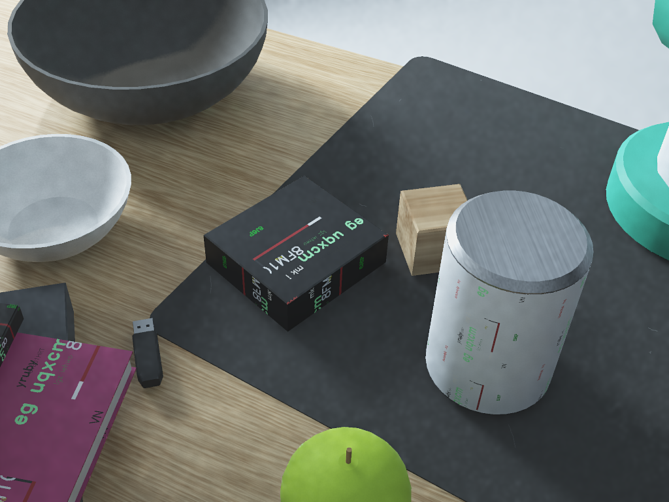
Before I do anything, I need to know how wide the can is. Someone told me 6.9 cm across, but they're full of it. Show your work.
Depth: about 44.9 cm
Opposite edges: (438, 280), (570, 324)
Size in the image = sqrt((570 - 438)^2 + (324 - 280)^2) = 139 px
Focal length: about 860 px
True size = depth * size in the image / focal length = 44.9 * 139 / 860 = 7.3 cm
